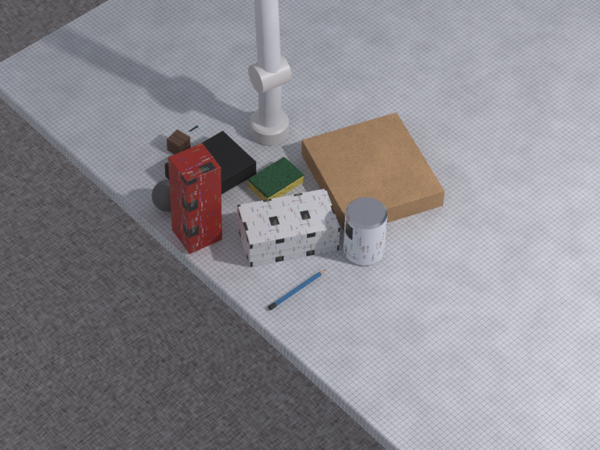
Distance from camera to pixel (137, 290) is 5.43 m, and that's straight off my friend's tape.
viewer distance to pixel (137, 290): 5.43 m
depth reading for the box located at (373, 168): 4.34 m
